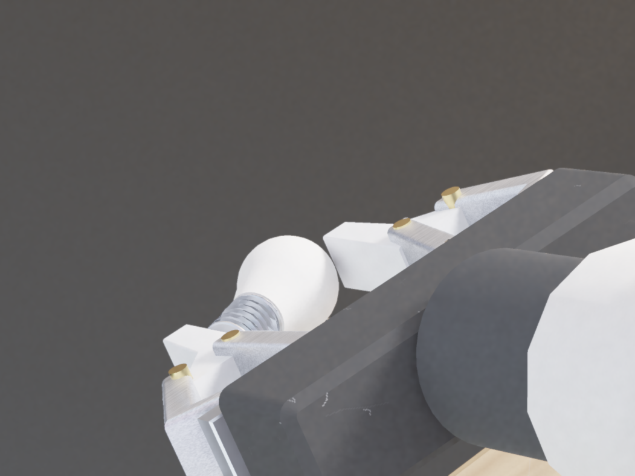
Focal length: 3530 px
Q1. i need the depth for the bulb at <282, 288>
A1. 82.1 centimetres

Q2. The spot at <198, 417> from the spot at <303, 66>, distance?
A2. 120.6 centimetres

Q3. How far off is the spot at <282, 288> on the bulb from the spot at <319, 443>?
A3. 9.8 centimetres

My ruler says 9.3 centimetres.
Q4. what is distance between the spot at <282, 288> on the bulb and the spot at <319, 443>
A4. 9.3 centimetres

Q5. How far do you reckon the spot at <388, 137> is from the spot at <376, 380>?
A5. 113.8 centimetres

